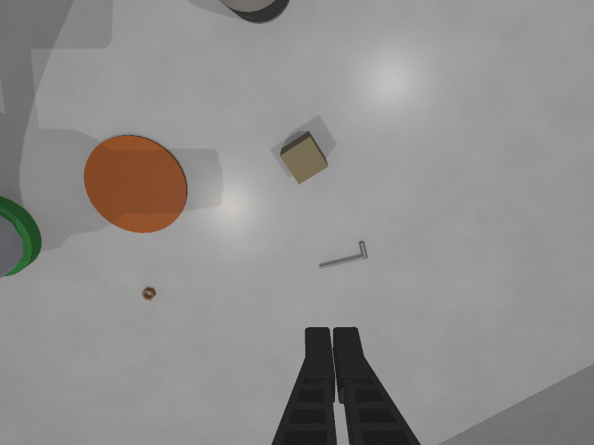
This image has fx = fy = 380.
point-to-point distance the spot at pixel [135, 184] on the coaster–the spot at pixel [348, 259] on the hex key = 24 centimetres
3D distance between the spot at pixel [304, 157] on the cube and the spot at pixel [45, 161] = 26.5 centimetres
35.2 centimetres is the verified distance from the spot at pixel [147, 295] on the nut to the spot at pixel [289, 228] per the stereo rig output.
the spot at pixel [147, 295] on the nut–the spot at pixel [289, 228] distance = 35.2 centimetres
